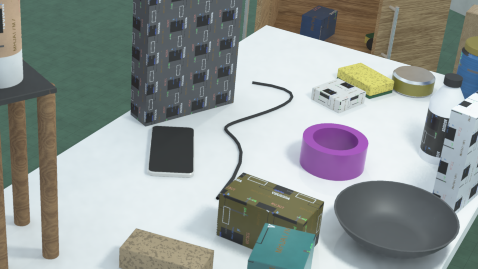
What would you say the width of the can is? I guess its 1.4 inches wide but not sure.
About 3.3 inches.

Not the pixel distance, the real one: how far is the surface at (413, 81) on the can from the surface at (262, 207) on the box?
About 24.5 inches.

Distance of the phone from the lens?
About 55.5 inches.

